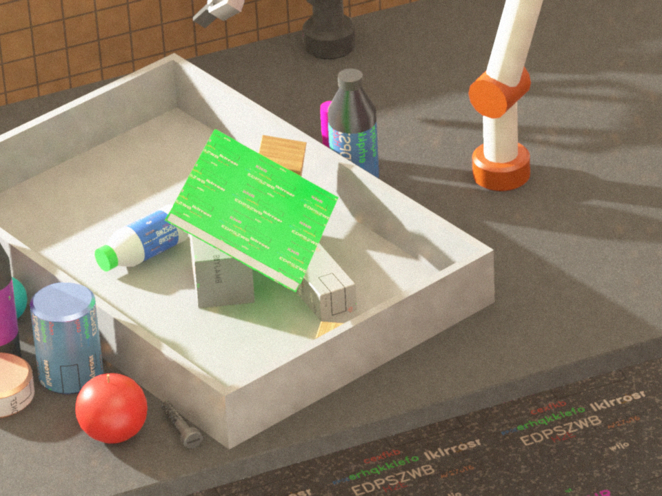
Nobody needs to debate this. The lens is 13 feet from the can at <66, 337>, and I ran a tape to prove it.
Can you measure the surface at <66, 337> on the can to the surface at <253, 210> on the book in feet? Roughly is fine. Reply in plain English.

Going straight from the surface at <66, 337> on the can to the surface at <253, 210> on the book covers 1 foot.

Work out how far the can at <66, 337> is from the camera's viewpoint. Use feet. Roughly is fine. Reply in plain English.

The z-distance from the camera to the can at <66, 337> is 13 feet.

